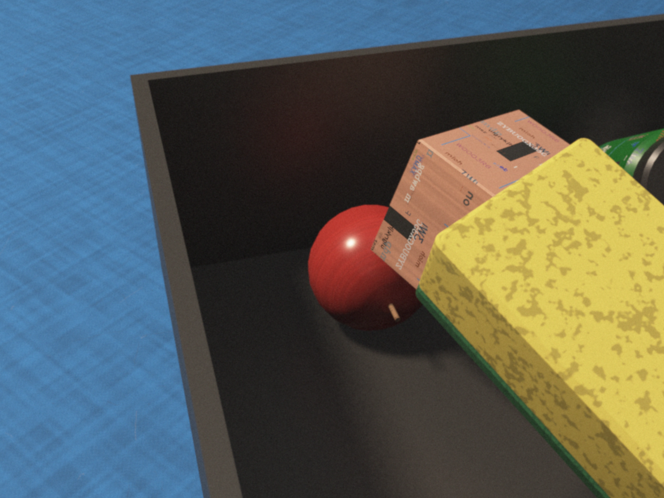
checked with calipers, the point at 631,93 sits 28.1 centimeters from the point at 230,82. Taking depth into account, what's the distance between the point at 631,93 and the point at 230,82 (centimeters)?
28.1 centimeters
